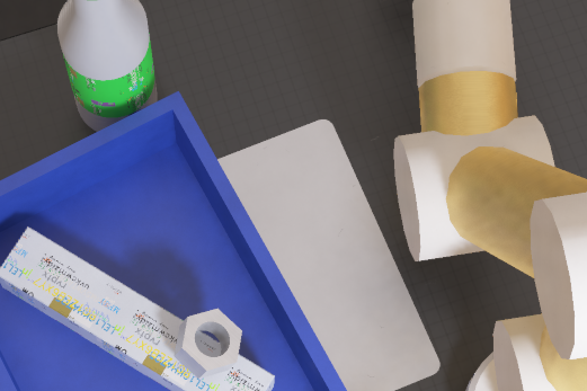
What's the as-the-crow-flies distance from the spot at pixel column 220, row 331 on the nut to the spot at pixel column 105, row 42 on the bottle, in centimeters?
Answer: 21.1 centimeters.
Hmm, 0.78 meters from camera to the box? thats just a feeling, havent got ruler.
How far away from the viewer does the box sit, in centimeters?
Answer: 116 centimeters.
